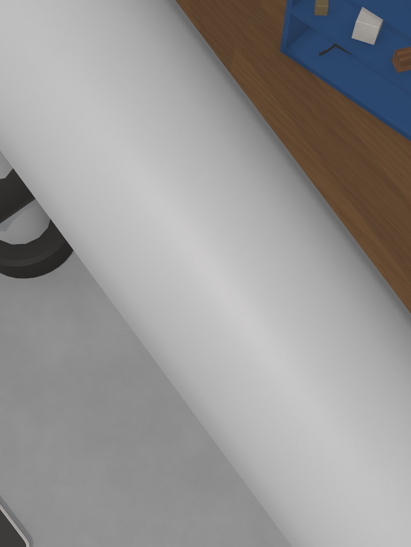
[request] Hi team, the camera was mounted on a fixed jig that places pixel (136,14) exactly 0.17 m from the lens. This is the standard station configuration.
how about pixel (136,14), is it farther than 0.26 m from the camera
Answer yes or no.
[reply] No
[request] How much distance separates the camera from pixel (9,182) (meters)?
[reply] About 0.61 m
